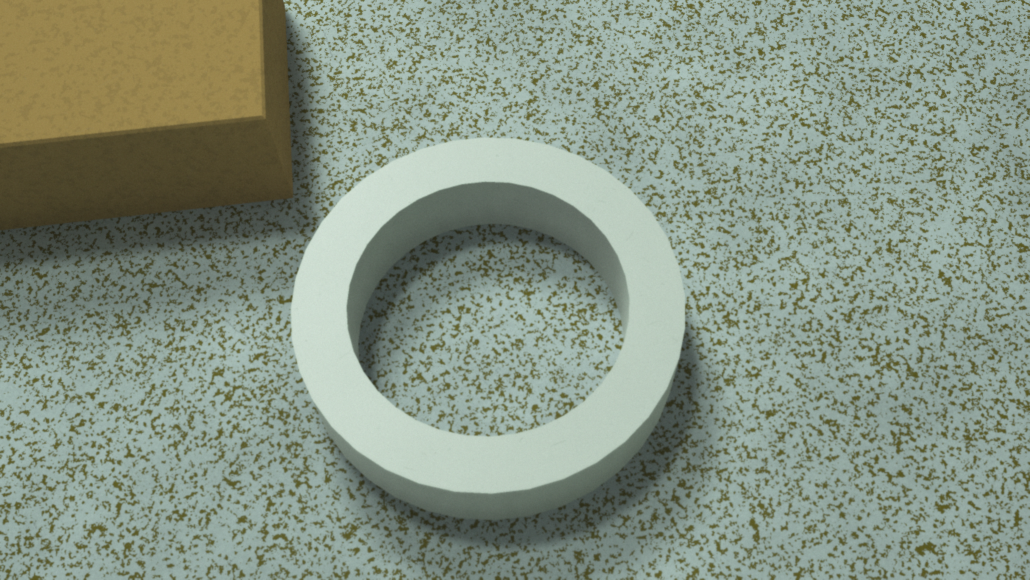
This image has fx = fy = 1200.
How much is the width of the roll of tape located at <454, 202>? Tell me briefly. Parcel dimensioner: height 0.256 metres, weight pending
0.105 metres
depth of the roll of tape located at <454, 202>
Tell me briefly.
Roughly 0.345 metres.
